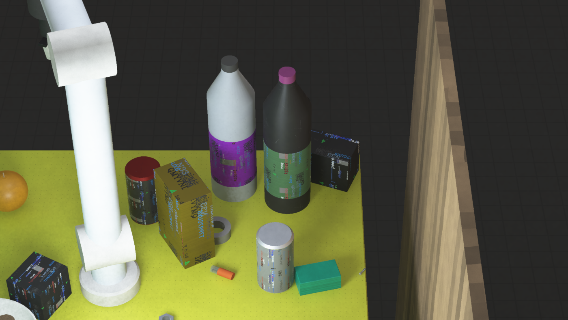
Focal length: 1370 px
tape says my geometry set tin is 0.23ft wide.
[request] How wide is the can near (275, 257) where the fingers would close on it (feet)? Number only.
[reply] 0.2
